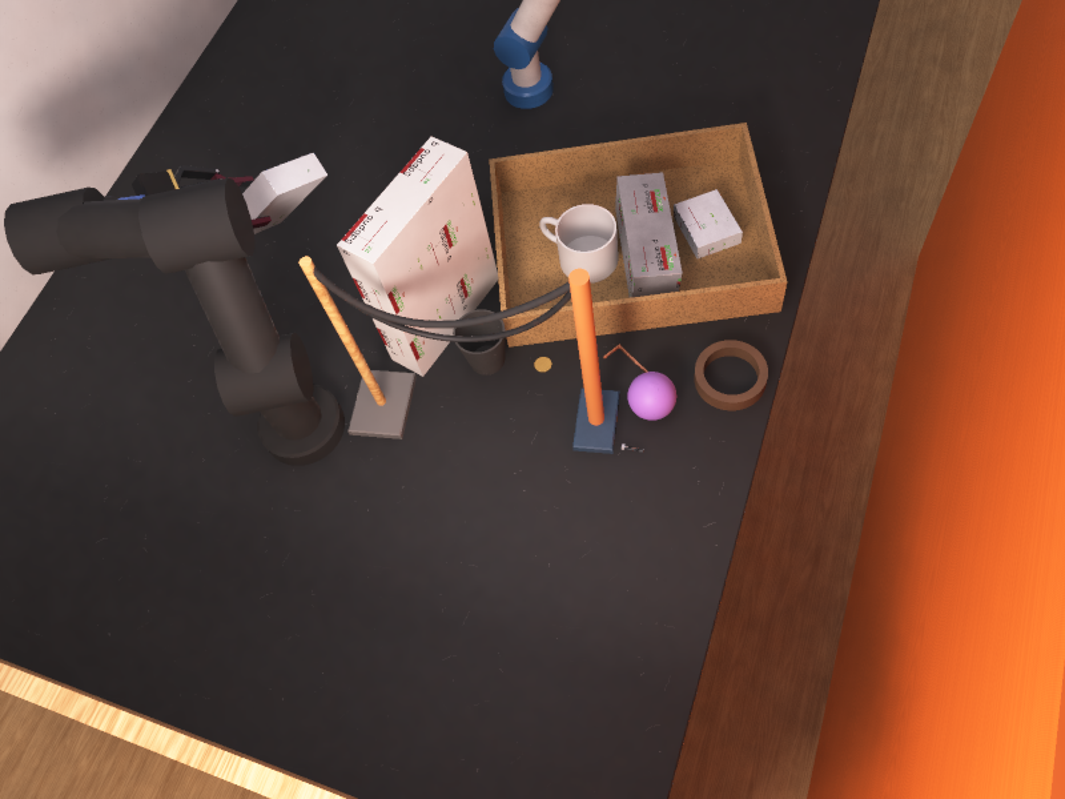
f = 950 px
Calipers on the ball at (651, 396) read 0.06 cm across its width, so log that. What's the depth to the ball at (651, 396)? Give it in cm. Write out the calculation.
0.06 cm can't be right, so I'll go by the picture.
Physical size ≈ 6.2 cm
Endpoints: (629, 396), (675, 396)
Size in pixels = 675 − 629 = 46 px
Distance = focal length × physical size ÷ size in pixels = 950 × 6.2 ÷ 46 = 128.0 cm
